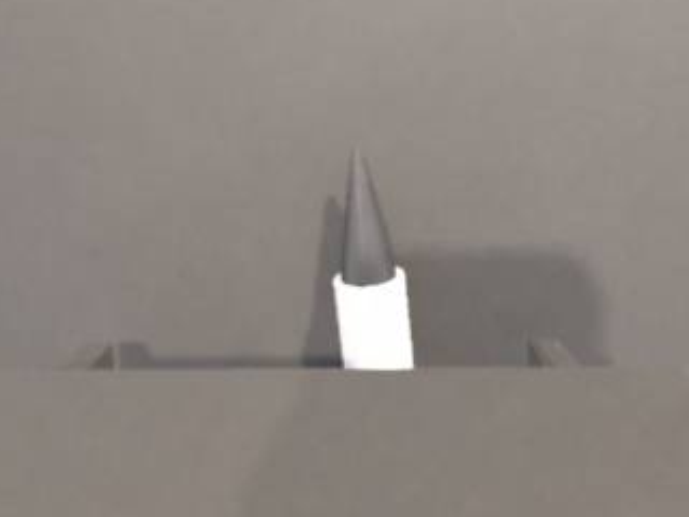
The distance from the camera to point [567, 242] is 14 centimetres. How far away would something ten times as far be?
140 centimetres
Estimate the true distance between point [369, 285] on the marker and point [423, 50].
5.1 centimetres
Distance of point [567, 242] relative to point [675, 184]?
2.6 centimetres
